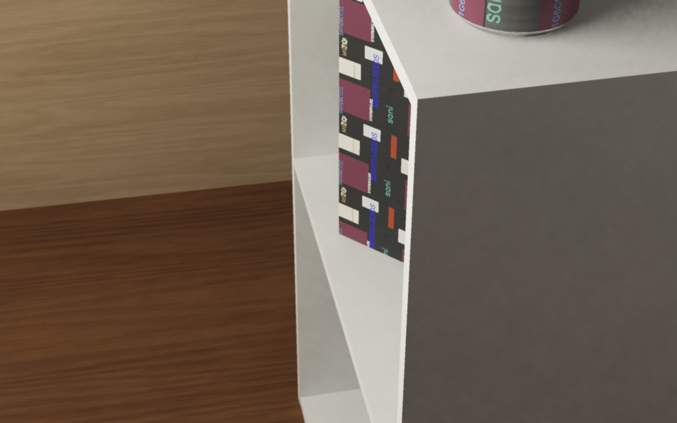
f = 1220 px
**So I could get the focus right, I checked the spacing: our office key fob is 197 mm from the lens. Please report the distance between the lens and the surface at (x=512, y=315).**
652 mm.

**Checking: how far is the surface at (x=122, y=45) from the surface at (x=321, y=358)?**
425 mm.

